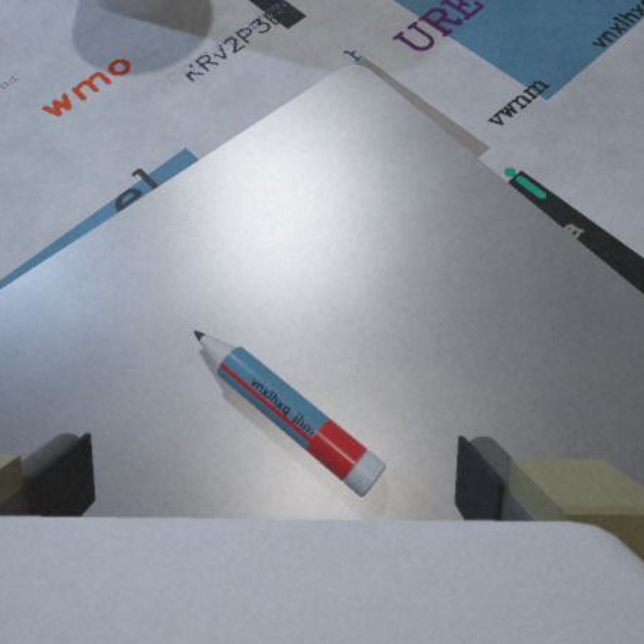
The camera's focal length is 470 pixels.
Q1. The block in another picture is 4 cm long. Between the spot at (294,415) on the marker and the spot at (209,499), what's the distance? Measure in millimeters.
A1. approx 53 millimetres

